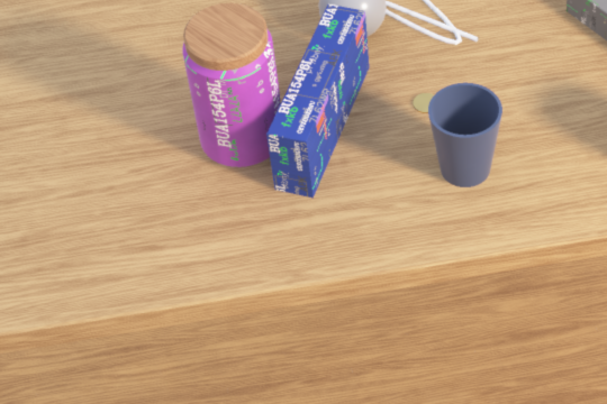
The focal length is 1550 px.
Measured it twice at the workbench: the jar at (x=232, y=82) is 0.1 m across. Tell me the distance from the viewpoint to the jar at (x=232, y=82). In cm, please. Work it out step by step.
Physical size ≈ 10.0 cm, as given
Edges: (190, 91), (277, 78)
Size in pixels = √((277 - 190)² + (91 - 78)²) = 88 px
Distance = focal length × physical size / size in pixels = 1550 × 10.0 / 88 = 176.1 cm
